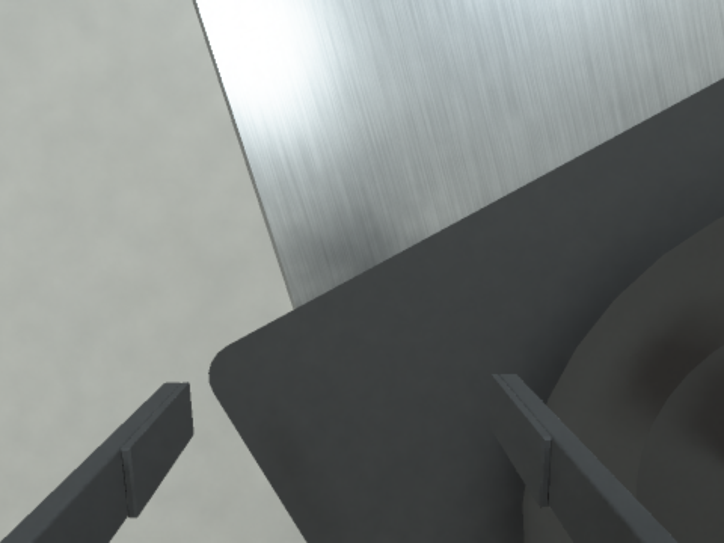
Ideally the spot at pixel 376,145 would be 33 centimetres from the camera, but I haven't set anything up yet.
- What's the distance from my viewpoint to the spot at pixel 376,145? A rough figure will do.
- 18 centimetres
